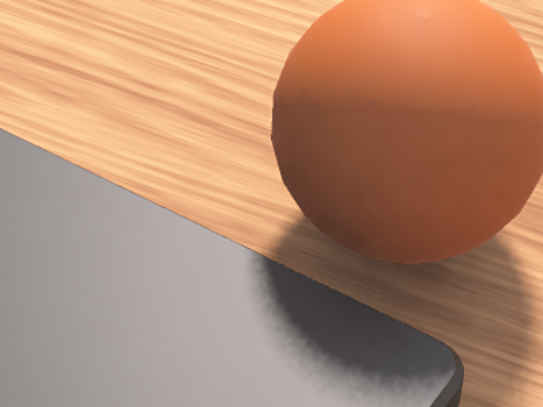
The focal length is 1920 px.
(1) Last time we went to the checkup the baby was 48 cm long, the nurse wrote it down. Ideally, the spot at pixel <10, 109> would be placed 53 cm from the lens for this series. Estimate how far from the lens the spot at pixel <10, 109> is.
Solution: That's 47.5 cm.
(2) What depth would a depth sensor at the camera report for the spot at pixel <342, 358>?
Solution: About 40.3 cm from the camera.
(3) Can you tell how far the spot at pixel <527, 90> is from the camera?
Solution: Looks like 40.9 cm.
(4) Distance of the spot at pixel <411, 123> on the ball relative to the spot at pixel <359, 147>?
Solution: Approximately 1.2 cm.
